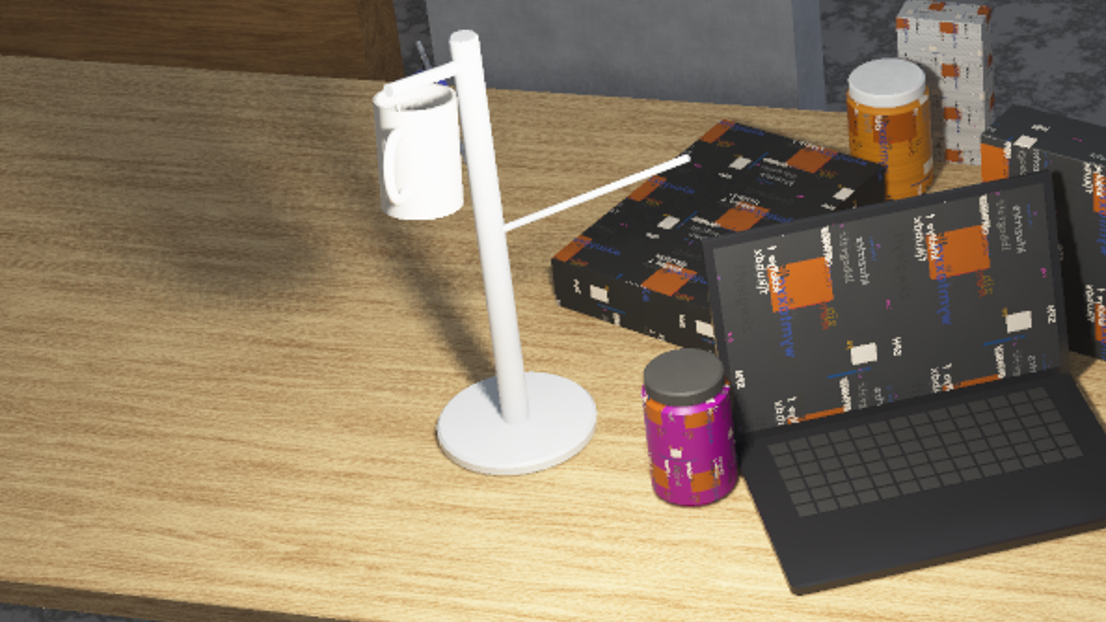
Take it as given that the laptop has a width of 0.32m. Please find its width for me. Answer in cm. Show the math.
Physical size ≈ 32.0 cm (from the question)
So the width is 32.0 cm.
